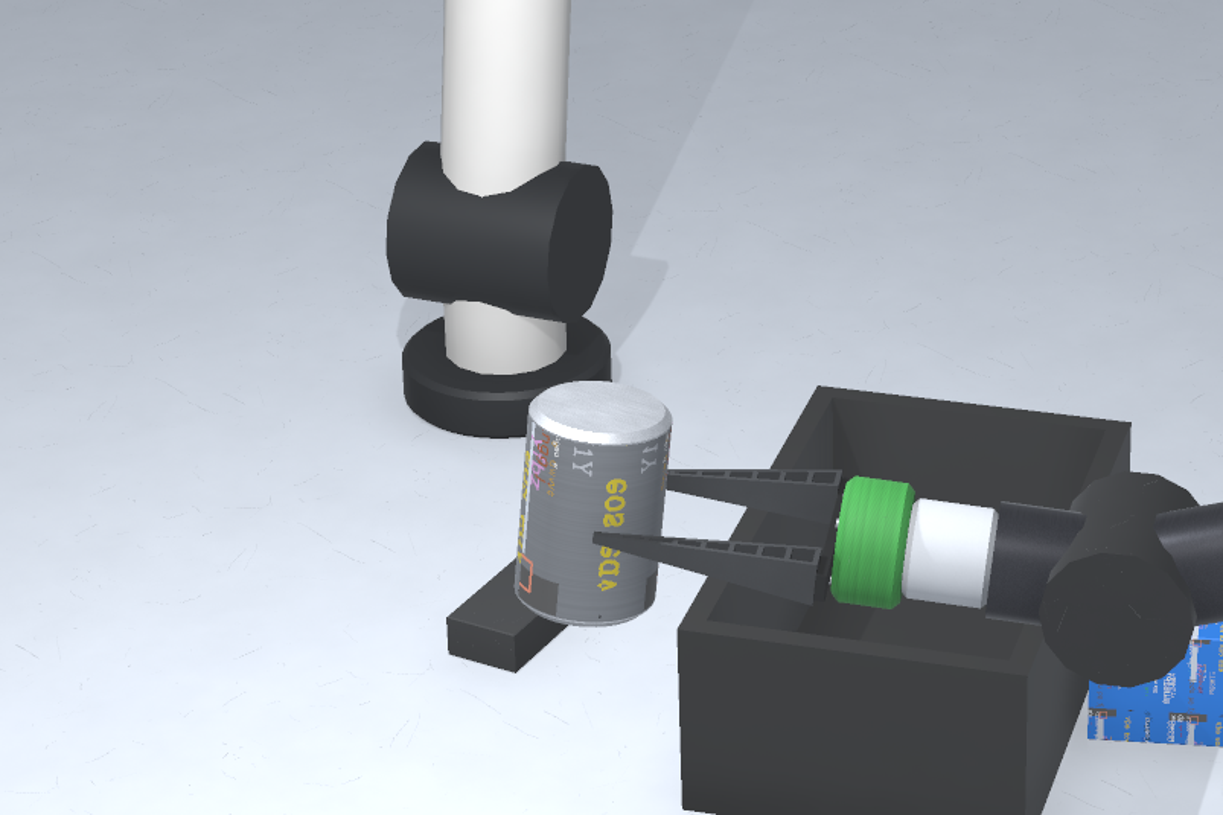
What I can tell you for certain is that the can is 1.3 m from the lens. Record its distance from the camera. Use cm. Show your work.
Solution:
Depth ≈ 130.0 cm, as given
There's nothing to calculate: the depth is 130.0 cm.
